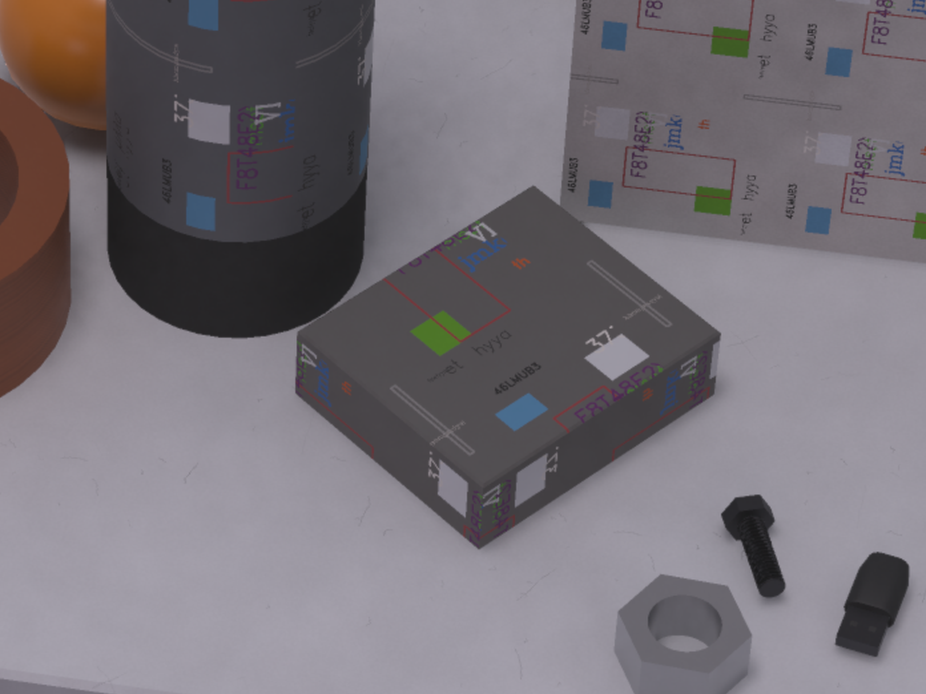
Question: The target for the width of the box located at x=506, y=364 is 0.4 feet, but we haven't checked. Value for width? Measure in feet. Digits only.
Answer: 0.3

